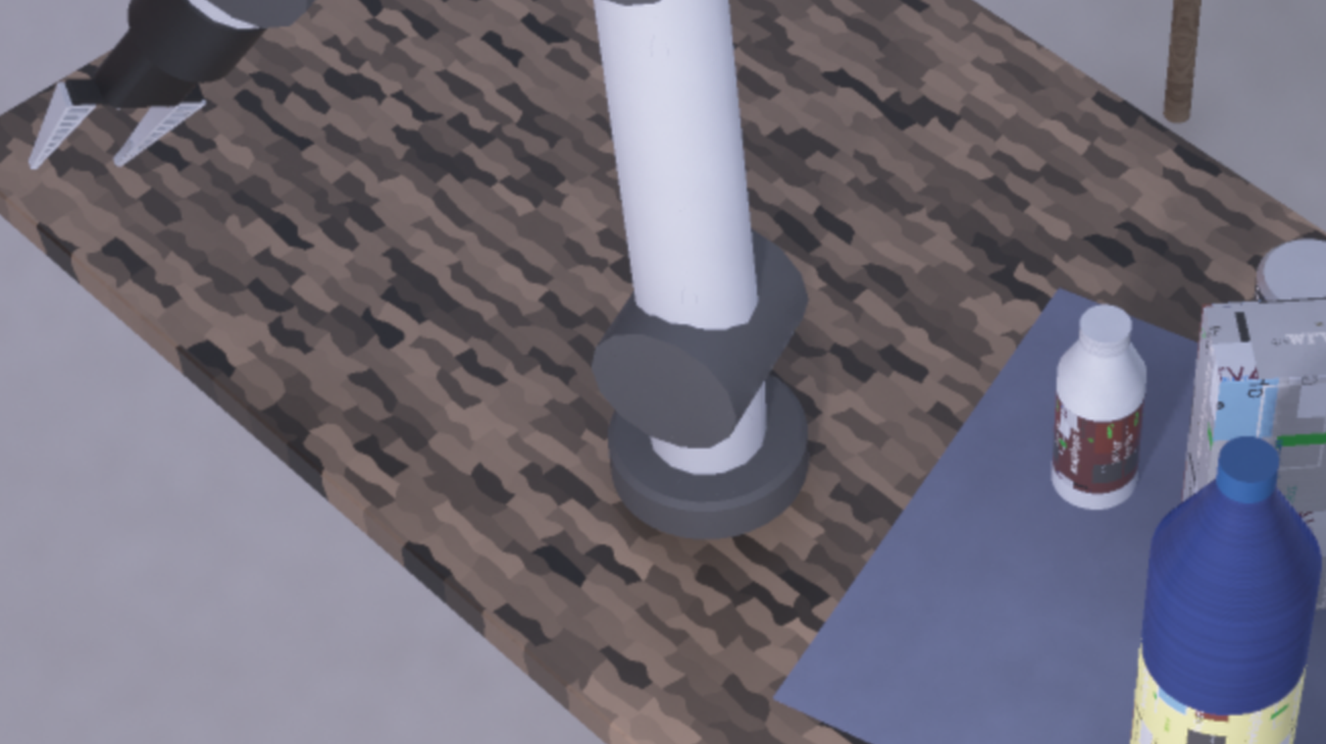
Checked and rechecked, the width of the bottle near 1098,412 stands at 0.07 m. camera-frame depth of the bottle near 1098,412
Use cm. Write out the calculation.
Actual size = 7.0 cm, as given
Opposite edges: (1055, 404), (1142, 410)
Size in the image = √((1142 - 1055)² + (410 - 404)²) = 87 px
Focal length ≈ 3160 px
Depth = focal length × actual size / size in the image = 3160 × 7.0 / 87 = 254.3 cm
